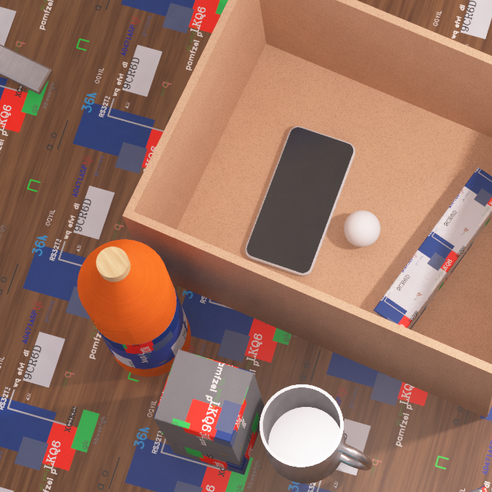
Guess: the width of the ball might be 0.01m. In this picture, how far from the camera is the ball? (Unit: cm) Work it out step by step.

Physical span ≈ 3.8 cm
Edge pixels: (344, 228), (379, 228)
Span in the image = 379 − 344 = 35 px
Focal length ≈ 2040 px
Depth = focal length × physical span ÷ span in the image = 2040 × 3.8 ÷ 35 = 221.5 cm
